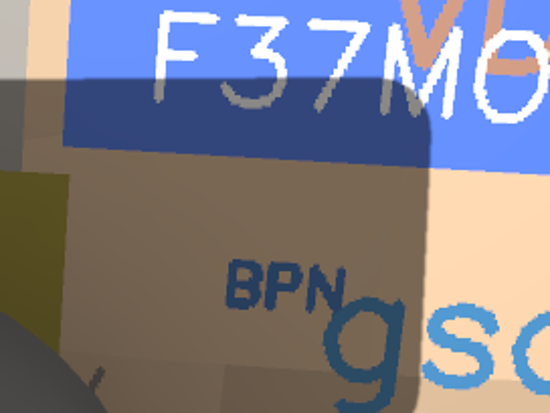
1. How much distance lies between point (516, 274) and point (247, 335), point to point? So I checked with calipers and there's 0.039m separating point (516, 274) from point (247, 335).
0.039m
